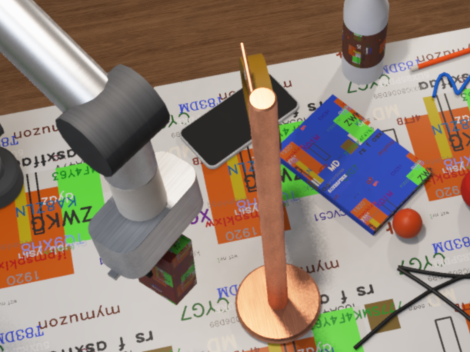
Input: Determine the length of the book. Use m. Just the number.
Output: 0.18
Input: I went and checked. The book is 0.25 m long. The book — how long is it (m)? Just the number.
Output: 0.25
